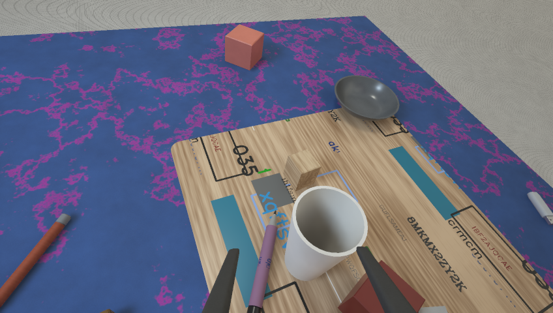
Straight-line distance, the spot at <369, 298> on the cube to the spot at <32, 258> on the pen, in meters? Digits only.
0.332
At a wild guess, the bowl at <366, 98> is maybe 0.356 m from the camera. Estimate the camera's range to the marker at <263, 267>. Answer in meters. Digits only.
0.309
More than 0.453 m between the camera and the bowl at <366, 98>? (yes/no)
yes
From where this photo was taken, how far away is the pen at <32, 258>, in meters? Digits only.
0.288
